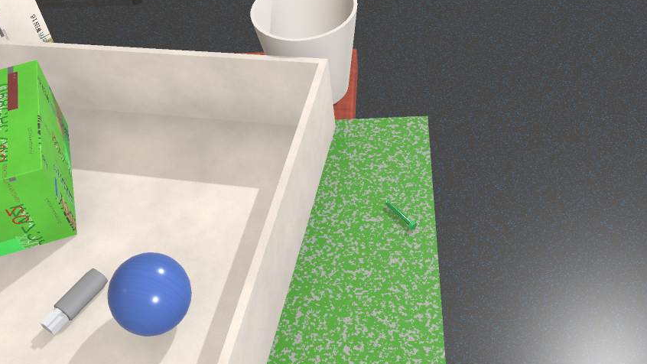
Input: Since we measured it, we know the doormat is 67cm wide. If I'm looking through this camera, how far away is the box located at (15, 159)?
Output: about 54.5cm
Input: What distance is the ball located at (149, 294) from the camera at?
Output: about 48.8cm
